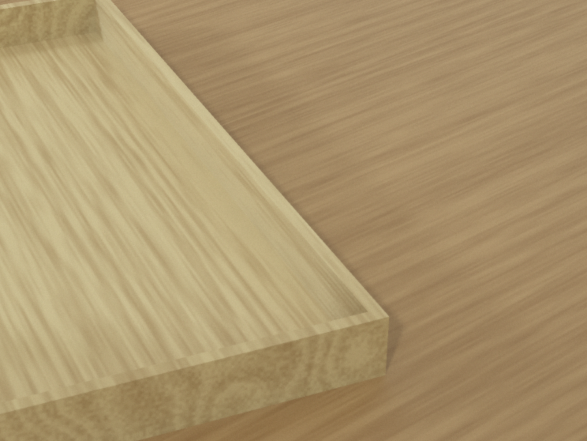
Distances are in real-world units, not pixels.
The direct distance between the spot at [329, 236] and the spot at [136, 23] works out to 175 mm.
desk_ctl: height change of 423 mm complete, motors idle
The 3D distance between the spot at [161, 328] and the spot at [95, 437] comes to 50 mm.
